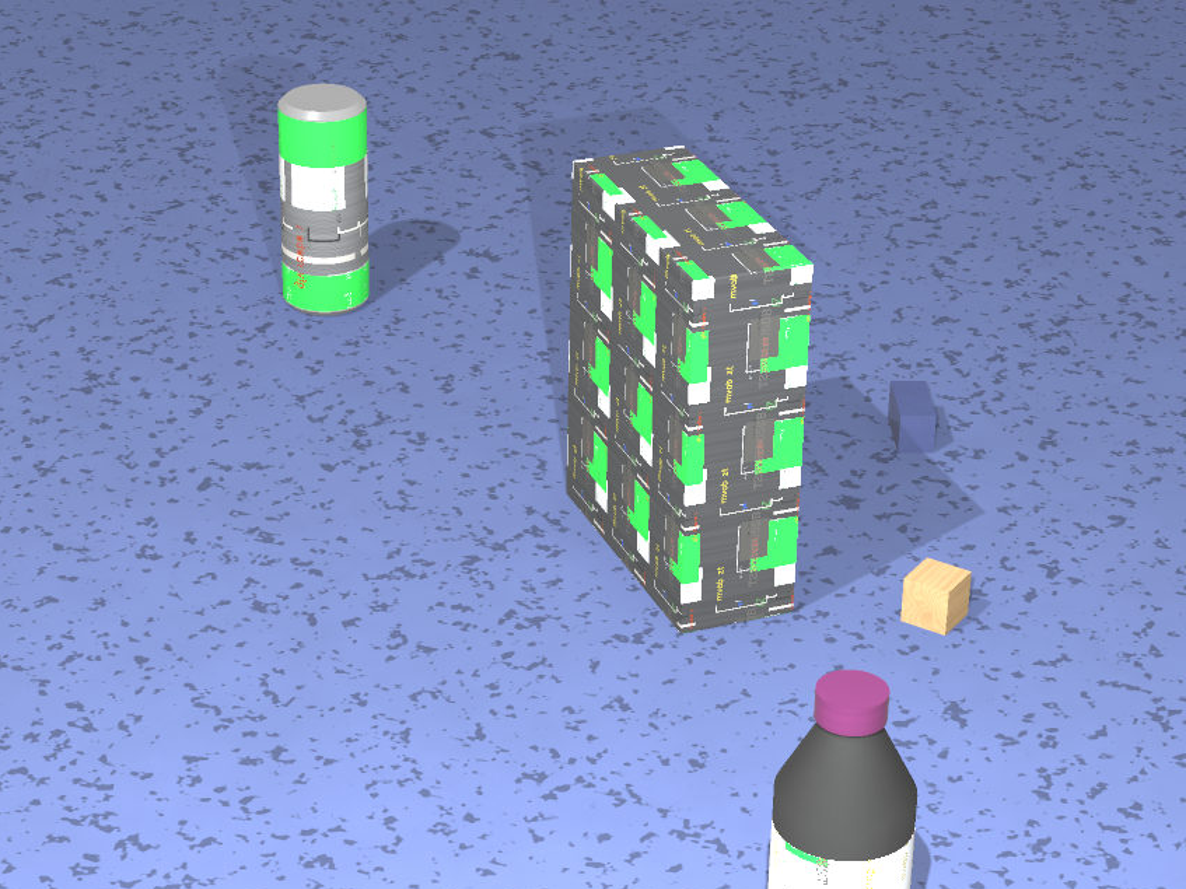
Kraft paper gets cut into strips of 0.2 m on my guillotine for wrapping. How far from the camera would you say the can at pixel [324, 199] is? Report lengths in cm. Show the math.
Physical size ≈ 14.1 cm
Opposite edges: (321, 84), (326, 315)
Size in pixels = √((326 - 321)² + (315 - 84)²) = 231 px
Focal length ≈ 3220 px
Distance from the camera = focal length × physical size / size in pixels = 3220 × 14.1 / 231 = 196.5 cm
